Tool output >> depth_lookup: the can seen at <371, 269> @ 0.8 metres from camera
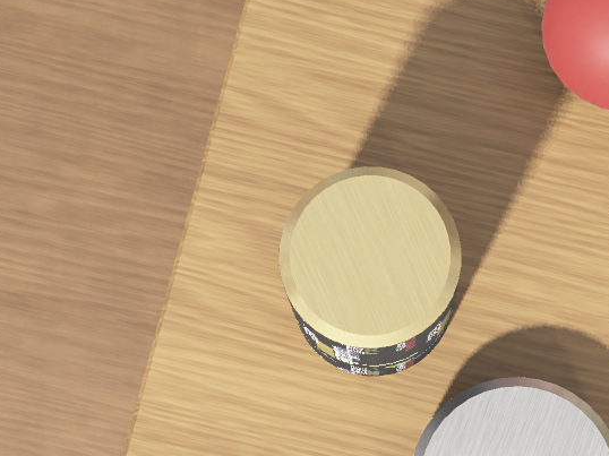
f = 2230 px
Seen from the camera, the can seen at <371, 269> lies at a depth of 0.8 metres.
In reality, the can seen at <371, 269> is 0.064 metres wide.
